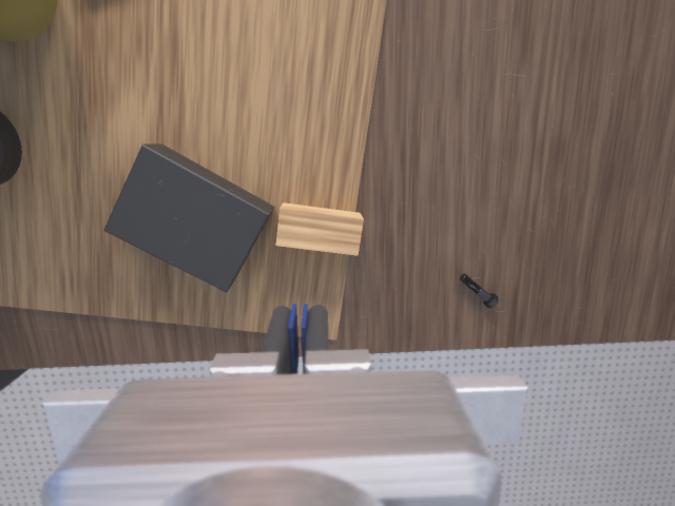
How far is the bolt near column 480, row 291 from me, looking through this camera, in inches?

11.1

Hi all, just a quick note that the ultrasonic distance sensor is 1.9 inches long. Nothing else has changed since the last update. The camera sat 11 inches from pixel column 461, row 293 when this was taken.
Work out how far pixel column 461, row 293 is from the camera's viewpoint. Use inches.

11

